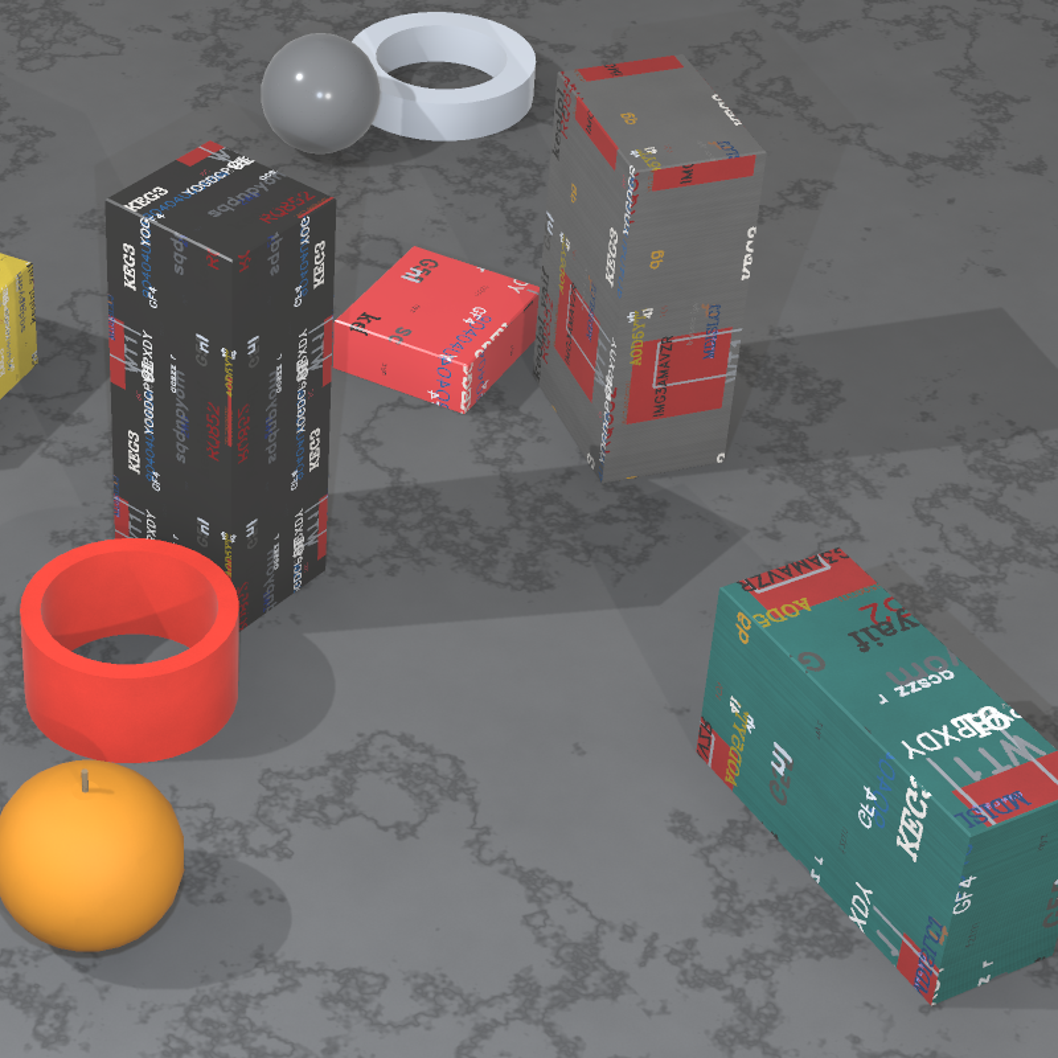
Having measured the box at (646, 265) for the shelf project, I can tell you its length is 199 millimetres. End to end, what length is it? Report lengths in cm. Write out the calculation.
Real span ≈ 19.9 cm (as stated)
Answer: 19.9 cm
